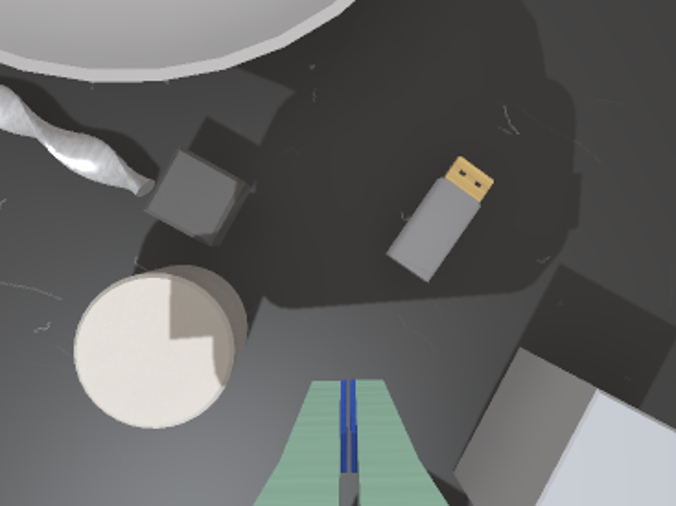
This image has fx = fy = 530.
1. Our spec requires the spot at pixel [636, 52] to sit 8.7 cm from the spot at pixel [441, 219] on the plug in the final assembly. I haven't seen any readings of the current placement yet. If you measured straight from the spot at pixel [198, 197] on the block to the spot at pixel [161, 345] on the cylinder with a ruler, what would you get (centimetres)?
4.2
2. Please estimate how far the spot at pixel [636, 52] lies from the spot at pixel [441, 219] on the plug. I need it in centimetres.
9.1
